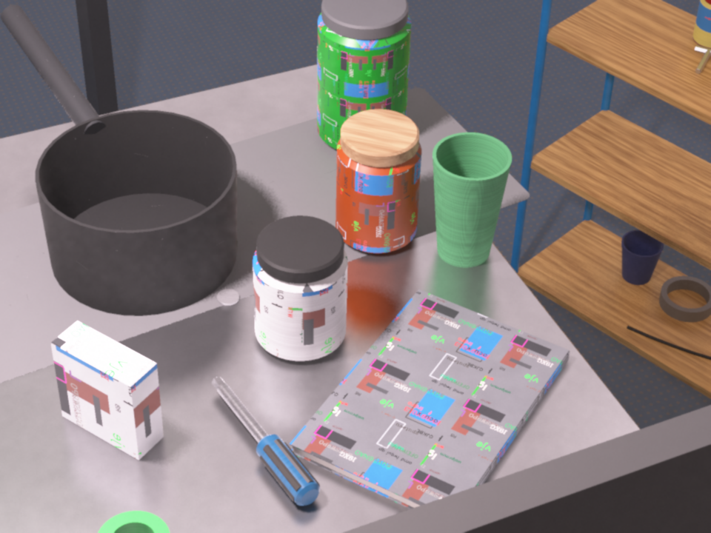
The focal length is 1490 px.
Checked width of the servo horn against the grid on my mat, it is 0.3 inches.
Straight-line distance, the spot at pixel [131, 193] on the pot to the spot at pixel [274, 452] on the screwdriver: 14.2 inches.
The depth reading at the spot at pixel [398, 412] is 46.3 inches.
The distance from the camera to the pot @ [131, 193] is 54.4 inches.
